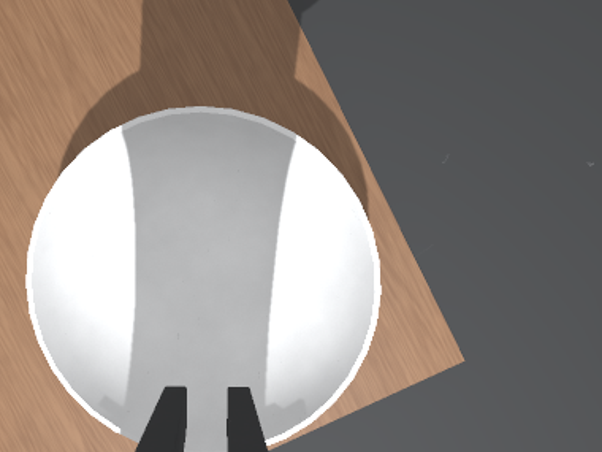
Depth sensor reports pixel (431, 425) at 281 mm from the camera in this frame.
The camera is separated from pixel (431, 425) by 281 mm.
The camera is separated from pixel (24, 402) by 262 mm.
